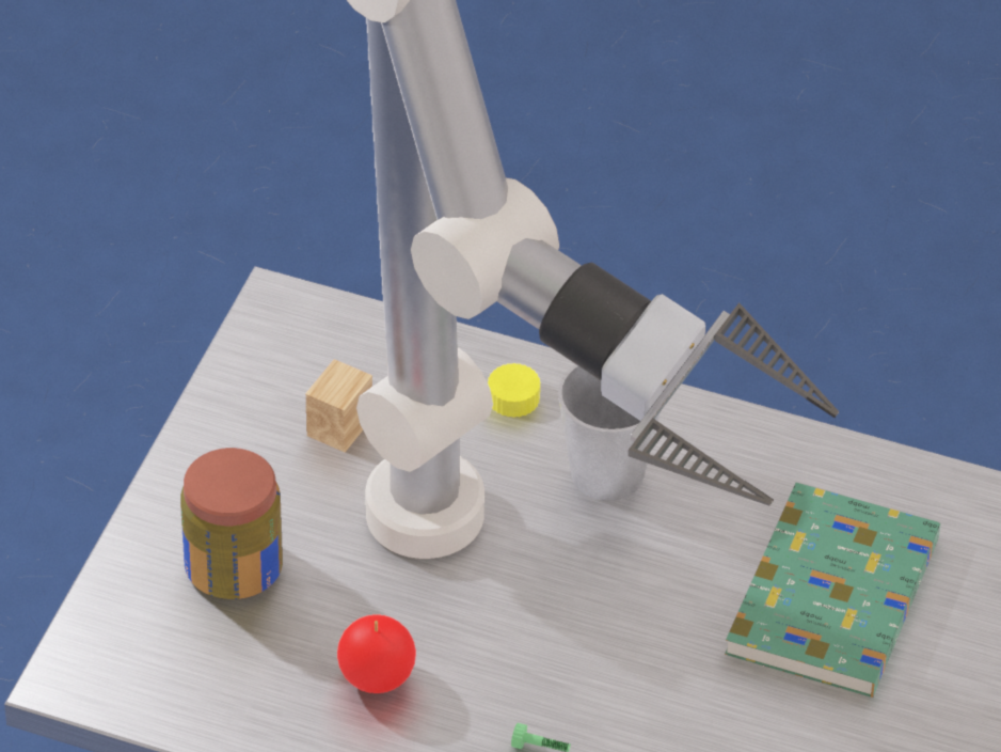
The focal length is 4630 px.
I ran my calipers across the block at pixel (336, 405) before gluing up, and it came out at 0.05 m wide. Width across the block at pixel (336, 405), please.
For the block at pixel (336, 405), the width is 0.05 m.
